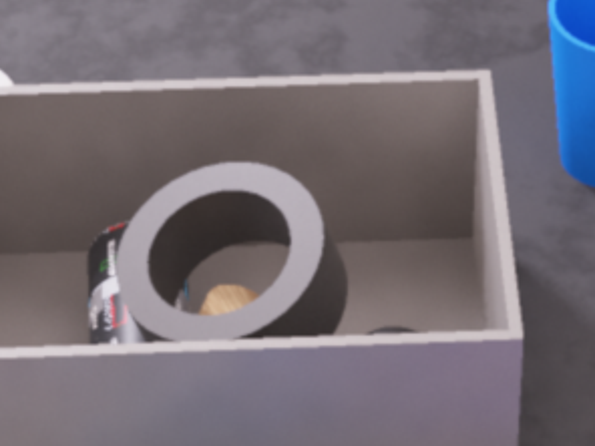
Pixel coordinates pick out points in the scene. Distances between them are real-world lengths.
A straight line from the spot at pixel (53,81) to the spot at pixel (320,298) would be 0.3 meters long.
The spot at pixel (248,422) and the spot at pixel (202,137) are 0.2 meters apart.
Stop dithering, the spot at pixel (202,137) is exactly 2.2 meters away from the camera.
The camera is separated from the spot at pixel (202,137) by 2.2 meters.
